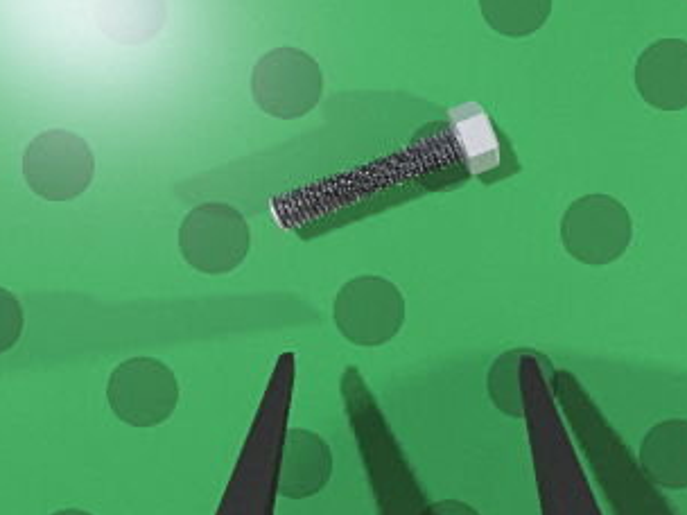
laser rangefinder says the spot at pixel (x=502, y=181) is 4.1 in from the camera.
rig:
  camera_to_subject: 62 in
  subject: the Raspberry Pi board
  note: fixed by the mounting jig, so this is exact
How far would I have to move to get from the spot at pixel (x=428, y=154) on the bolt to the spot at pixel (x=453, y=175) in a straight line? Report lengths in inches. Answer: 0.3
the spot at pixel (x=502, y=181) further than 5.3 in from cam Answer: No.
